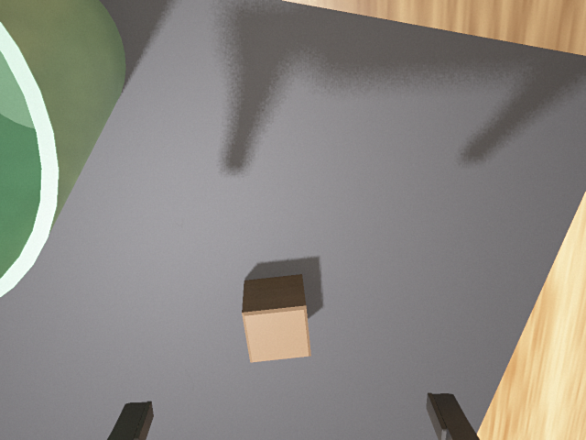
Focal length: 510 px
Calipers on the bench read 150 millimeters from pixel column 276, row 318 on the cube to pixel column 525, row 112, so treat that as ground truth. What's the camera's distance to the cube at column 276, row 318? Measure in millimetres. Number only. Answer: 240
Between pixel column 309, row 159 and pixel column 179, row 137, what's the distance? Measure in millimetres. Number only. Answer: 60
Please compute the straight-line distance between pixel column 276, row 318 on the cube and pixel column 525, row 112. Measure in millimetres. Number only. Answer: 150
